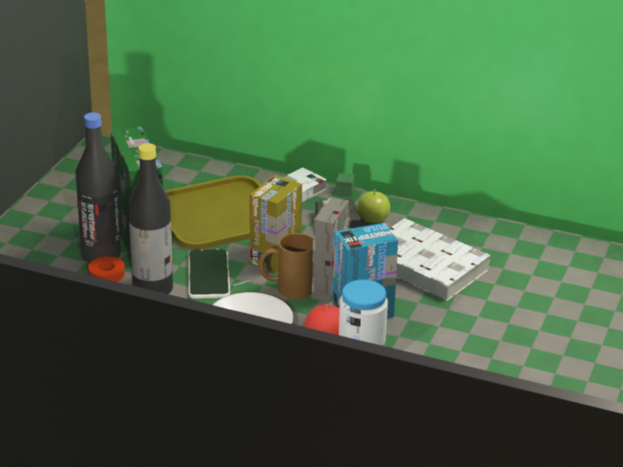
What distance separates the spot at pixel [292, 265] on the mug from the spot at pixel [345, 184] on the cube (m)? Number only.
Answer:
0.4
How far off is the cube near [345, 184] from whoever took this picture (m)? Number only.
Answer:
3.26
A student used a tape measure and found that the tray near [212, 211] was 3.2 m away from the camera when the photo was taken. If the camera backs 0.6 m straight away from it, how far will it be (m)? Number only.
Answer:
3.8
